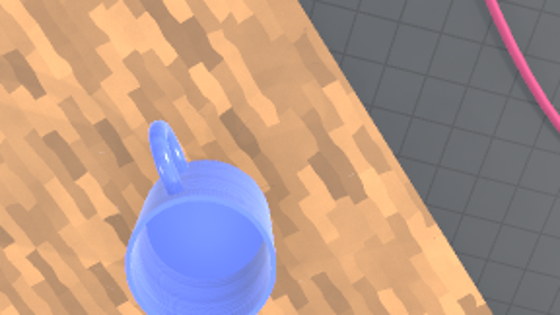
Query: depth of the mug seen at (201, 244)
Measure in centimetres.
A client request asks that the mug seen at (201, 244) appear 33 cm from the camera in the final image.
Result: 45.8
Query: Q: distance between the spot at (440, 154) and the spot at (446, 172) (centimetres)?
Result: 1.2
